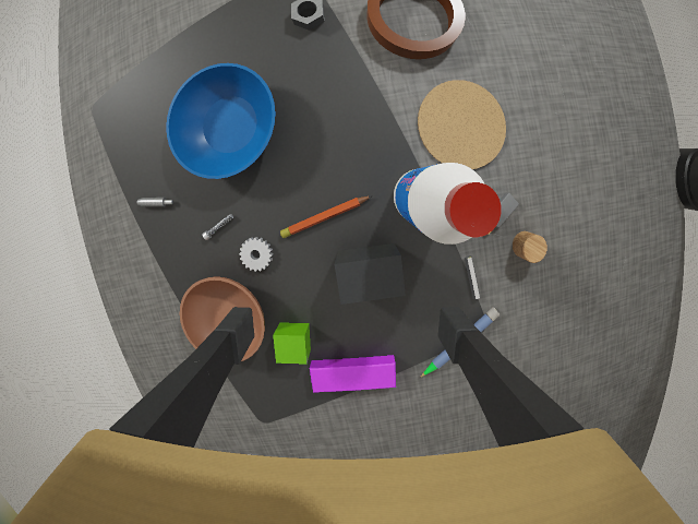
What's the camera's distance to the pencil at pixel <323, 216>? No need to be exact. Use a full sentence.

Along the camera's viewing axis, the pencil at pixel <323, 216> is 35 cm out.

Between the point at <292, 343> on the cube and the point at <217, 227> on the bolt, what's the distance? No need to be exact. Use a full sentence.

The point at <292, 343> on the cube and the point at <217, 227> on the bolt are 15 cm apart.

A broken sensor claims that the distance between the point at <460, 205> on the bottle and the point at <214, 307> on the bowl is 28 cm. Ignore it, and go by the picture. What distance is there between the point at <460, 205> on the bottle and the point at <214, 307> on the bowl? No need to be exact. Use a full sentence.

Measured point to point, the point at <460, 205> on the bottle and the point at <214, 307> on the bowl are 30 cm apart.

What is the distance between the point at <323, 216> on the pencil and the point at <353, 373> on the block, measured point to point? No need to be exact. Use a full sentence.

A straight line from the point at <323, 216> on the pencil to the point at <353, 373> on the block would be 17 cm long.

